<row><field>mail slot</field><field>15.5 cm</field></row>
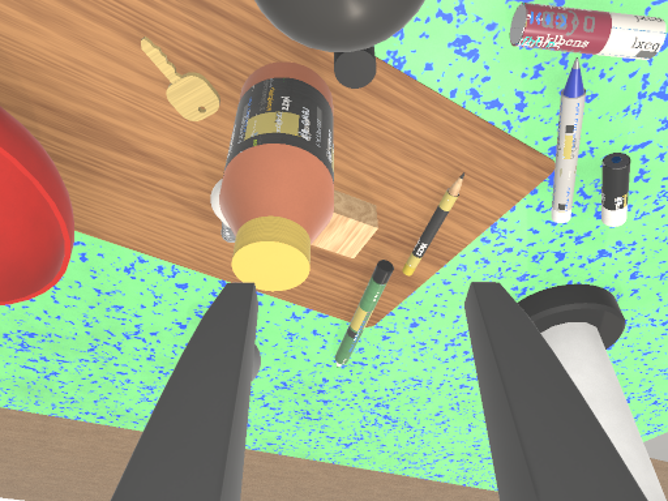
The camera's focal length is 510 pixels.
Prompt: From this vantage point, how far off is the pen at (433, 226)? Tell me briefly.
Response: 33.1 cm.

